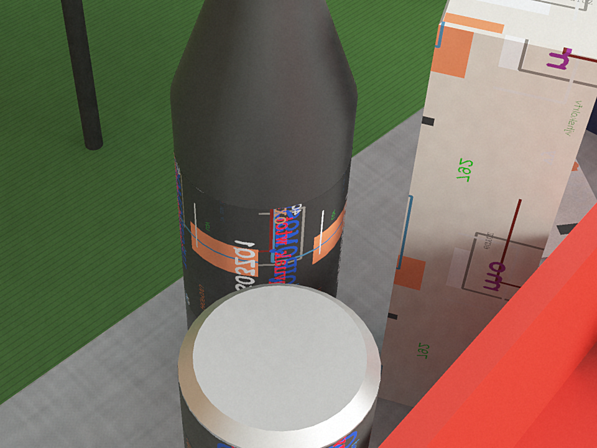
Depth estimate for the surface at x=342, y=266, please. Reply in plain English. The distance between the lens and the surface at x=342, y=266 is 45.2cm.
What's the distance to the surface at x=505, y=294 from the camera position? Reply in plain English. The camera is separated from the surface at x=505, y=294 by 33.9cm.
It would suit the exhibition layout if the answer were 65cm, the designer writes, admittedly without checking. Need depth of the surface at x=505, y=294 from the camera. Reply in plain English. The surface at x=505, y=294 is at a depth of 33.9cm.
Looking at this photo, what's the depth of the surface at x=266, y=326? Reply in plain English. The distance from the camera to the surface at x=266, y=326 is 26.4cm.
